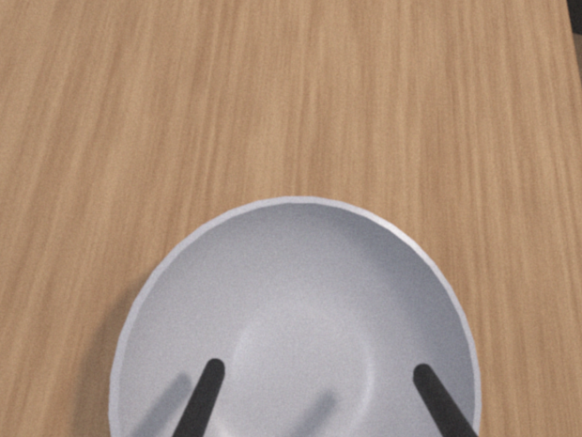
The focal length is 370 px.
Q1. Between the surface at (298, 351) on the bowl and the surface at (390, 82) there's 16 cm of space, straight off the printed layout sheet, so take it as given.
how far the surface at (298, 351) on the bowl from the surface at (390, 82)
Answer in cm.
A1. 16

